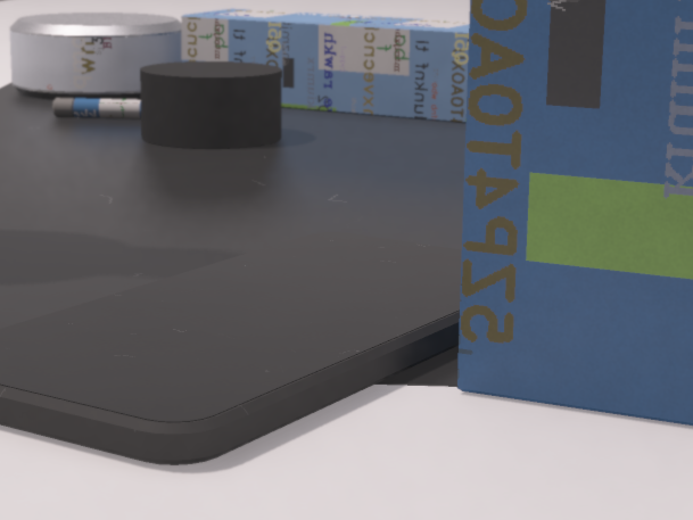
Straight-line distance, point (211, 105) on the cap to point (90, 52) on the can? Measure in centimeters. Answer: 15
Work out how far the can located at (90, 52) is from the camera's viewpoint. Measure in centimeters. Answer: 76
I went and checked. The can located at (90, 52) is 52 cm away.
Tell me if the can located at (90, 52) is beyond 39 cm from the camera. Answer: Yes
